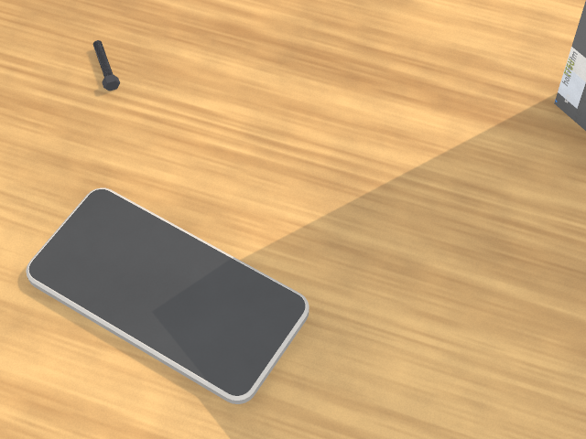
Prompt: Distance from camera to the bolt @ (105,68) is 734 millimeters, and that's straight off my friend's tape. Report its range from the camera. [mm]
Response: 734

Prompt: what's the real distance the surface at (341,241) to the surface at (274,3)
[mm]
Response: 198

